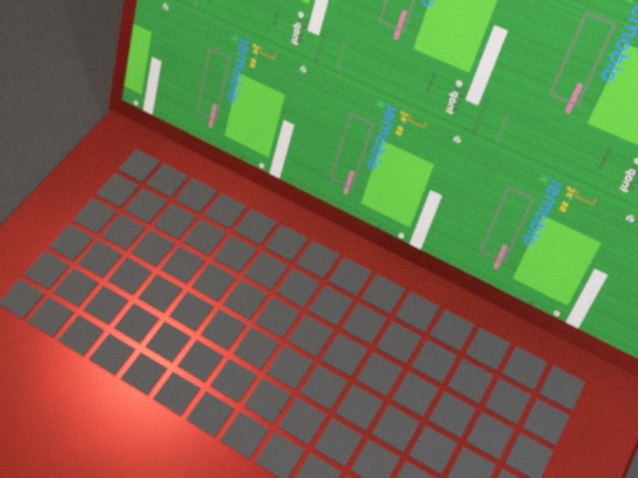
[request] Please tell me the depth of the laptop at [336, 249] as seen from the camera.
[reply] 425 mm.
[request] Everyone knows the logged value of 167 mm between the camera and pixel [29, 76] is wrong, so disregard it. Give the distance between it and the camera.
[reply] 502 mm.
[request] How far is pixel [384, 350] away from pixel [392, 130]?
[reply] 105 mm.
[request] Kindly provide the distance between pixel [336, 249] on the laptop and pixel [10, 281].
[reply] 165 mm.
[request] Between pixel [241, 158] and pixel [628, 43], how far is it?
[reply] 202 mm.
